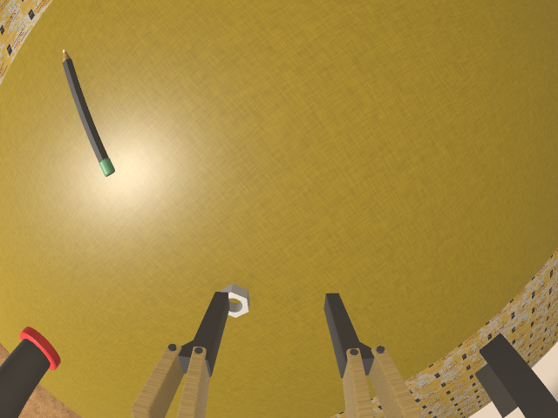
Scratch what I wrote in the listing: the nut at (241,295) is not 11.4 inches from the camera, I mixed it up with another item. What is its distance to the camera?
8.3 inches

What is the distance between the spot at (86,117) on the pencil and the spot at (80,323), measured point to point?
10.3 inches

